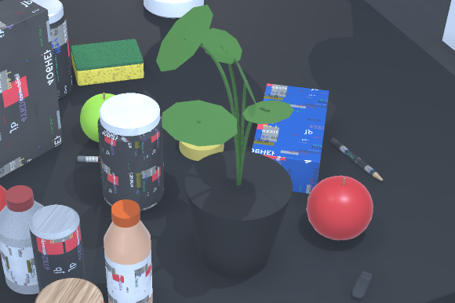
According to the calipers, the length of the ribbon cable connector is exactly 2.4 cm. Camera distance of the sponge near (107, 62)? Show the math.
Physical span ≈ 10.6 cm
Edge pixels: (73, 66), (142, 58)
Apparent span = √((142 - 73)² + (66 - 58)²) = 69 px
Focal length ≈ 850 px
Distance from the camera = focal length · physical span / apparent span = 850 · 10.6 / 69 = 130.6 cm
